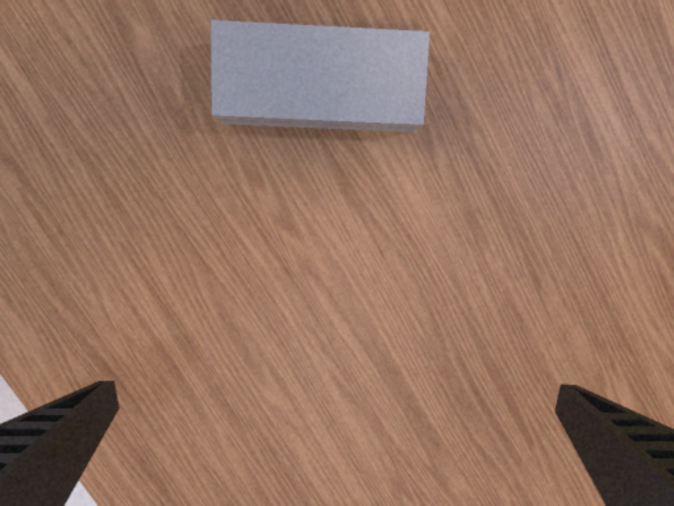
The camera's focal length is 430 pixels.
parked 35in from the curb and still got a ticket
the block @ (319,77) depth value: 7.9in.
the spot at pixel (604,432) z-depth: 3in.
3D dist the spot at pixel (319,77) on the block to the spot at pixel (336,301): 4.7in.
